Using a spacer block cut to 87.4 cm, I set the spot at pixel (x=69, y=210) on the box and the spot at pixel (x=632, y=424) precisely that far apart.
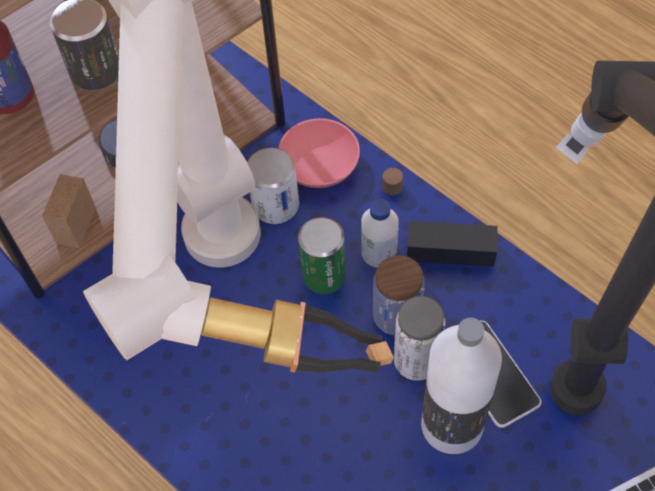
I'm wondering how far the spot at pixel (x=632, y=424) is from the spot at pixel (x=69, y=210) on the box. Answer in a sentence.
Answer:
It comes to 87.4 cm.
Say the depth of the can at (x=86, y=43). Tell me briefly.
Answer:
137.3 cm.
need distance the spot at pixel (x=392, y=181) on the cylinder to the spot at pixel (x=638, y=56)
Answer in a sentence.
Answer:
It comes to 162.4 cm.
